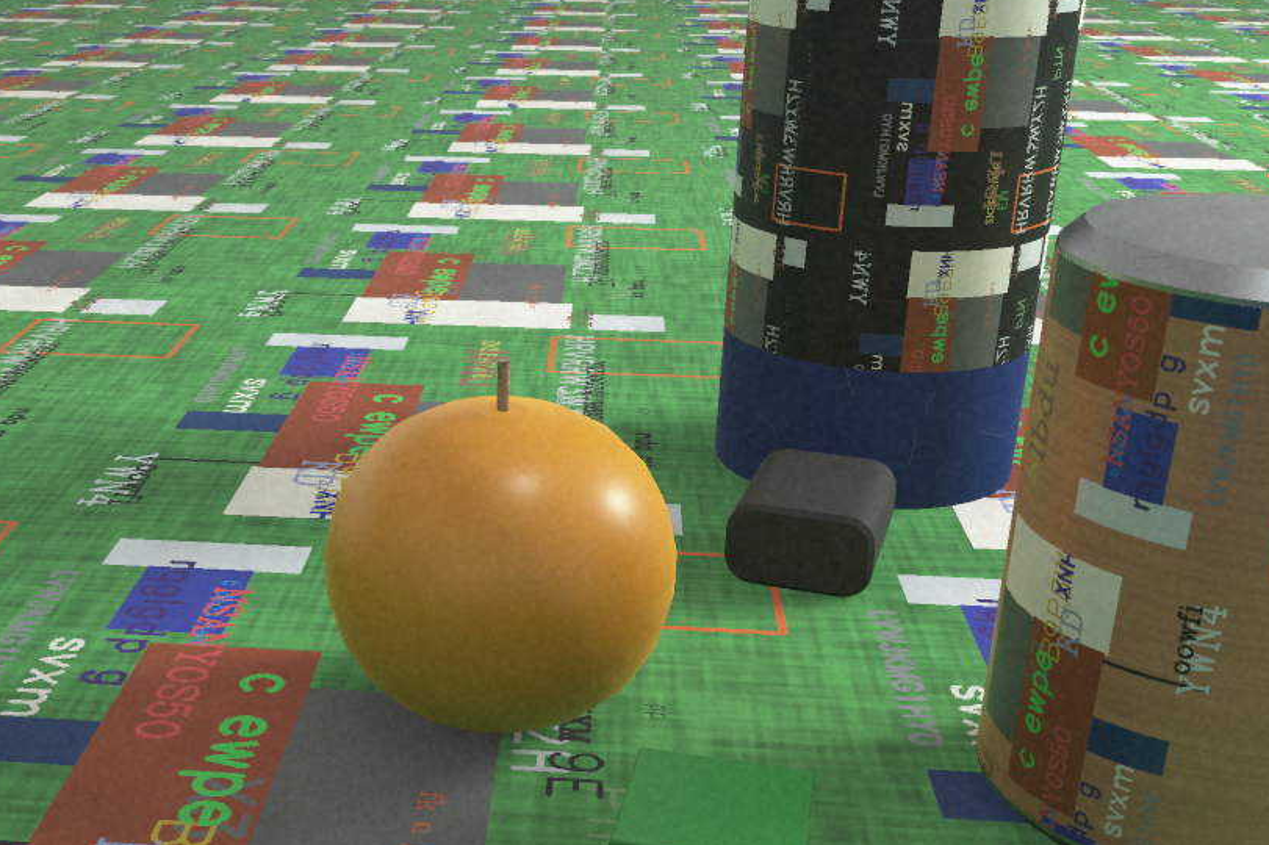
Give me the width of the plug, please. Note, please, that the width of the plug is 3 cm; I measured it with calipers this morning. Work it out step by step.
Real size = 3.0 cm (from the question)
No estimate is needed, so the answer is 3.0 cm.
